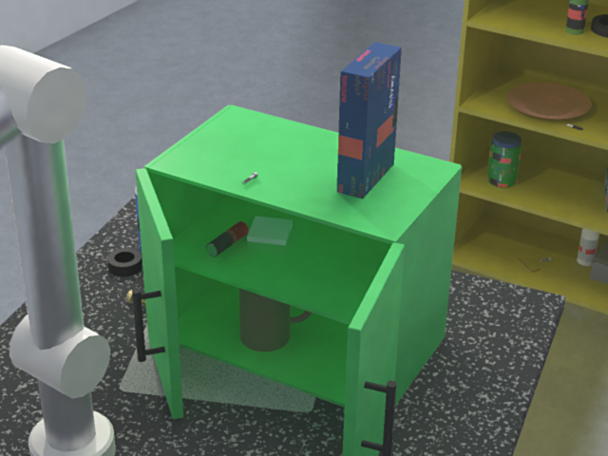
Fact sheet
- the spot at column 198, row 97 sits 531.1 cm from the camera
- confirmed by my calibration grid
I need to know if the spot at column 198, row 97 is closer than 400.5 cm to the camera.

No

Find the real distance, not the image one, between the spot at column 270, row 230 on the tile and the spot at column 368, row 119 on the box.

It comes to 35.5 cm.

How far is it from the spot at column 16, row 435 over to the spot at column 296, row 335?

Straight line: 49.5 cm.

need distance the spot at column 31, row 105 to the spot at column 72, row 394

It comes to 44.6 cm.

